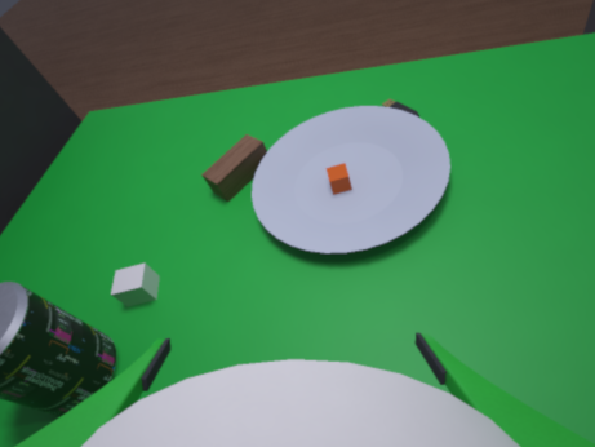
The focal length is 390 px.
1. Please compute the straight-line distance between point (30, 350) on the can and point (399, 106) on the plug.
407 millimetres
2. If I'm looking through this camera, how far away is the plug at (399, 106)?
436 millimetres
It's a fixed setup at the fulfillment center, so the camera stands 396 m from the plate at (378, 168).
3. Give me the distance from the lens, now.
About 396 millimetres, going by the photo. Is 396 m a typo?
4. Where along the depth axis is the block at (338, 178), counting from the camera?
375 millimetres
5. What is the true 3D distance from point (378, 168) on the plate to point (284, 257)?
132 millimetres
